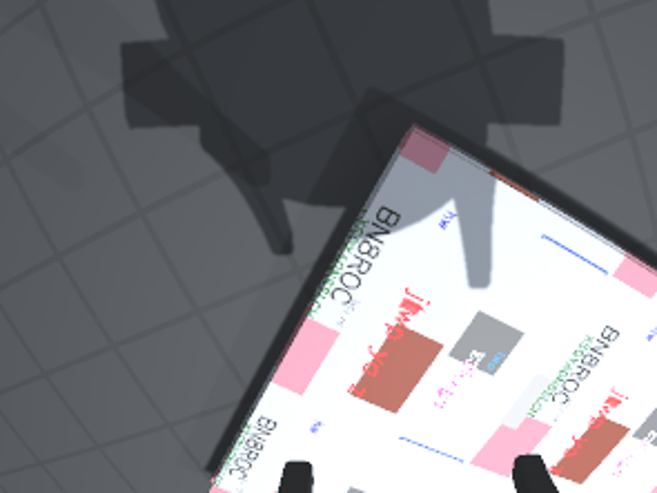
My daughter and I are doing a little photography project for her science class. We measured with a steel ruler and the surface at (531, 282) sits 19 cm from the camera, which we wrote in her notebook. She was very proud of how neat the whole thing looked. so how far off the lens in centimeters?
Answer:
The range from the camera to the surface at (531, 282) is 19 cm.
